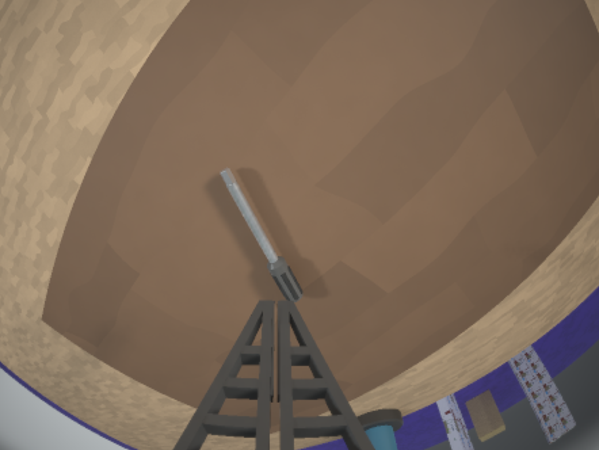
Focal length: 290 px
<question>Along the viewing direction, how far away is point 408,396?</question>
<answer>Point 408,396 sits about 37 centimeters away.</answer>
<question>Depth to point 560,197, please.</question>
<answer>Looks like 21.2 centimeters.</answer>
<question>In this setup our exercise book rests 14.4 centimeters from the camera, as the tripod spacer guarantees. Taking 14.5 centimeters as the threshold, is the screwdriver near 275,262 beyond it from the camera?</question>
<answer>yes</answer>
